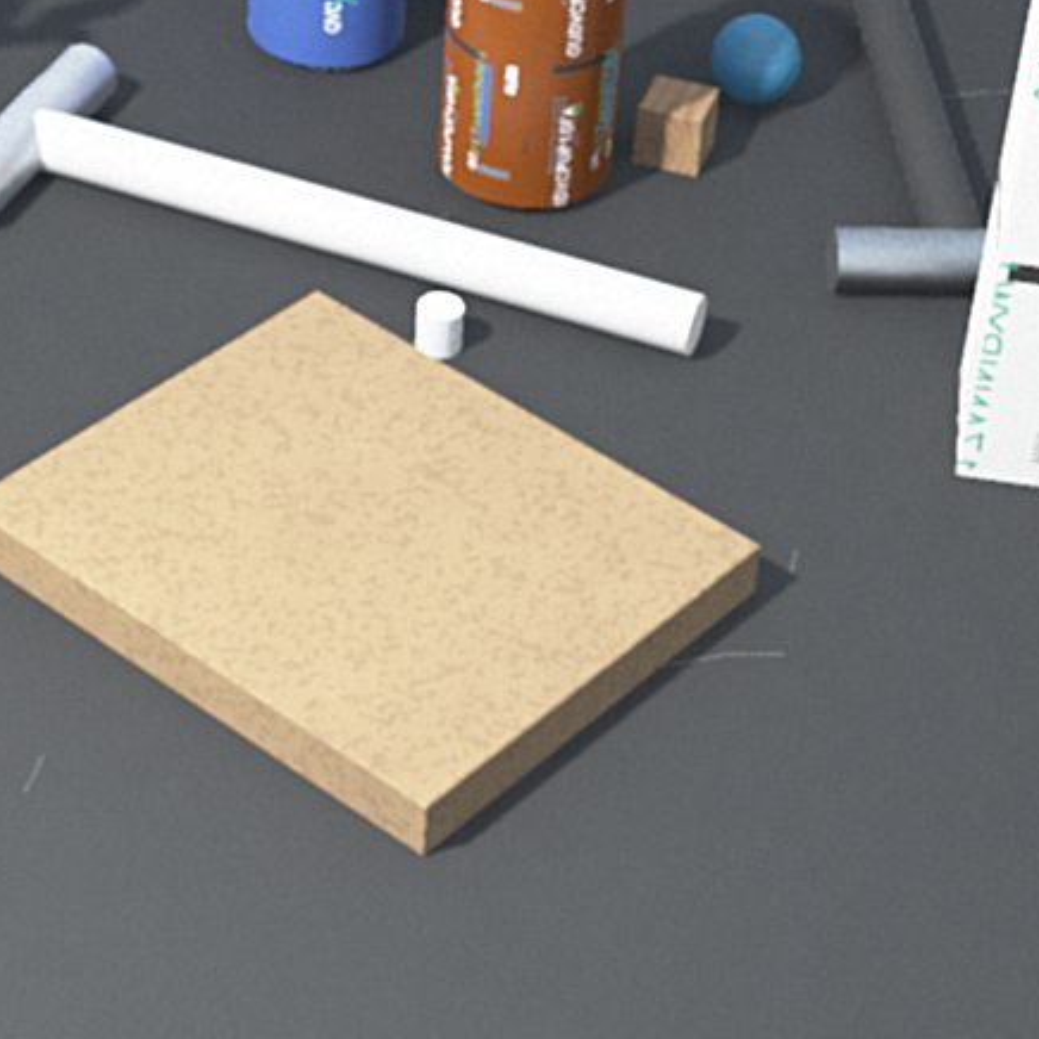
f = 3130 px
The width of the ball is 3.8 cm.
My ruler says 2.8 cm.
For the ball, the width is 2.8 cm.
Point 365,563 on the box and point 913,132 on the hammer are 27.8 cm apart.
